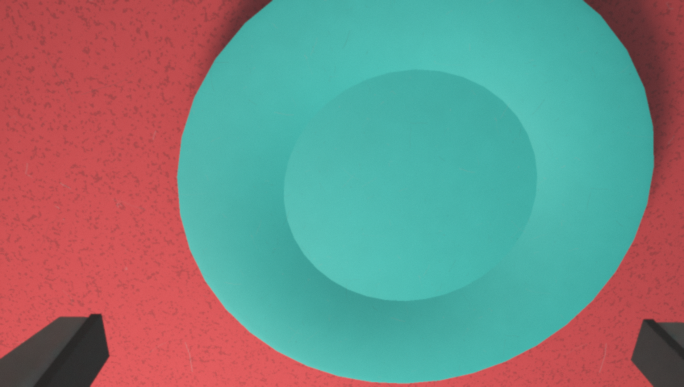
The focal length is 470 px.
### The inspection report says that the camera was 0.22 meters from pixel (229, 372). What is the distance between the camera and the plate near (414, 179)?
0.177 meters.

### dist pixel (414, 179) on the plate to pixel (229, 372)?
0.127 meters.

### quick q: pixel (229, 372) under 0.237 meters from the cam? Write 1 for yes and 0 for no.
1

